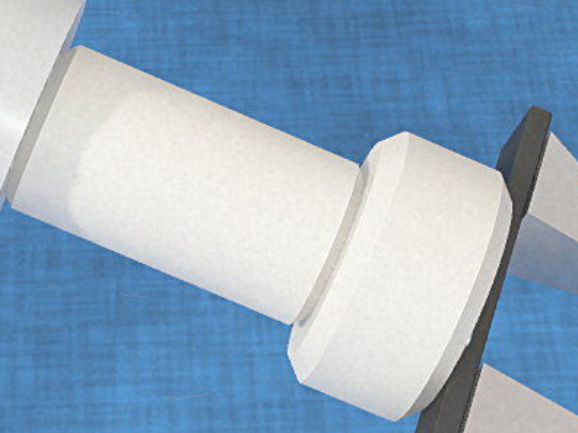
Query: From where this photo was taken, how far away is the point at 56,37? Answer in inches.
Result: Approximately 20.6 inches.
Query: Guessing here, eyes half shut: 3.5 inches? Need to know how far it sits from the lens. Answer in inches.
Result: Approximately 20.6 inches.
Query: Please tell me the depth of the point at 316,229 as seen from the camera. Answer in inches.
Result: Approximately 20.9 inches.
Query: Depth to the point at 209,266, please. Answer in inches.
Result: Approximately 21.1 inches.
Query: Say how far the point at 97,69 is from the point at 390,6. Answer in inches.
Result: Approximately 25.7 inches.
